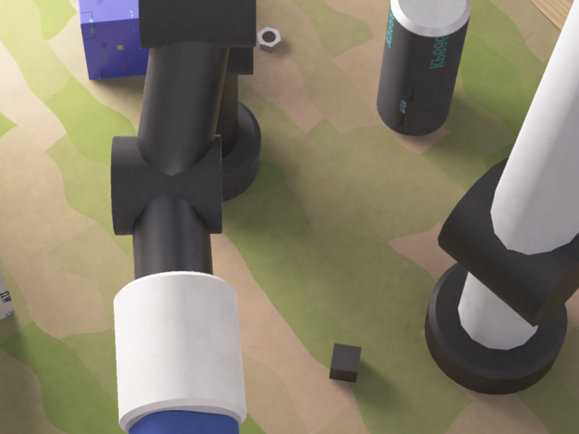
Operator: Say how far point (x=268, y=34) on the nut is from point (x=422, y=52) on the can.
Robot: 170 mm
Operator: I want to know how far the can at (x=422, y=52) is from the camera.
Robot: 1026 mm
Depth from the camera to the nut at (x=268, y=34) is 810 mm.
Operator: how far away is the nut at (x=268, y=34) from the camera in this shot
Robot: 810 mm
